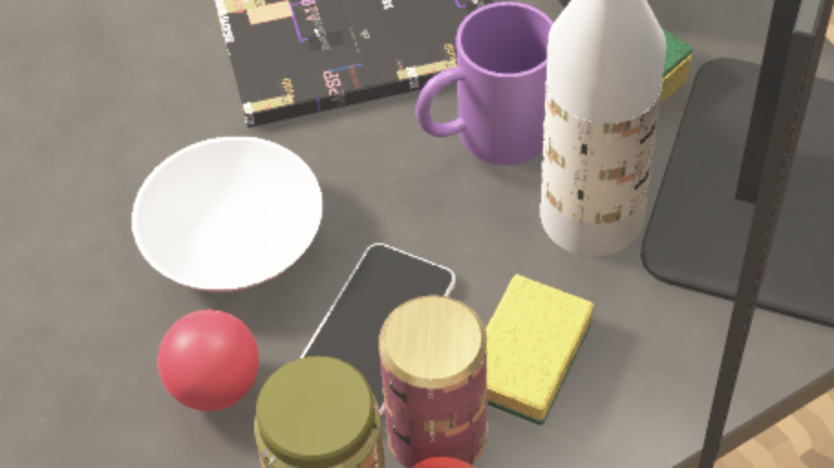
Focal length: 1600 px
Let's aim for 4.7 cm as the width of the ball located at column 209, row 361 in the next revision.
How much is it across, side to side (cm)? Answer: About 6.4 cm
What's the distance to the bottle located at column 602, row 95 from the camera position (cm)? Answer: About 101.7 cm
